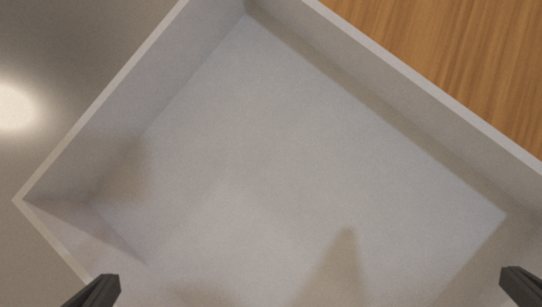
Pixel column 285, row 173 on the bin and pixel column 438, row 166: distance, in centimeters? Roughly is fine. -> 8
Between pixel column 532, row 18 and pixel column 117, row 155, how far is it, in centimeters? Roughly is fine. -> 25
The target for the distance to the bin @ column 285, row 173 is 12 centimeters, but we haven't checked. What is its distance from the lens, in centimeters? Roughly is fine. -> 22
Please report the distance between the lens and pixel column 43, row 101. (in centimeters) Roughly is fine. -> 26
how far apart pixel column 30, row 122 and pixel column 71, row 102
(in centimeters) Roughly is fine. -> 3
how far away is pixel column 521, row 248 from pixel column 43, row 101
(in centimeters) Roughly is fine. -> 30
